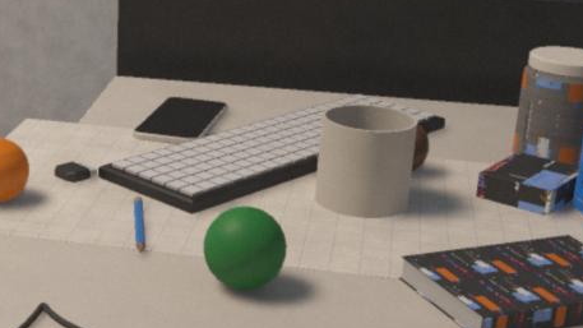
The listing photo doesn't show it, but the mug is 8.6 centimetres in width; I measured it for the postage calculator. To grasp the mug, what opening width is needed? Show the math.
Real span = 8.6 cm, as given
No estimate is needed, so the answer is 8.6 cm.
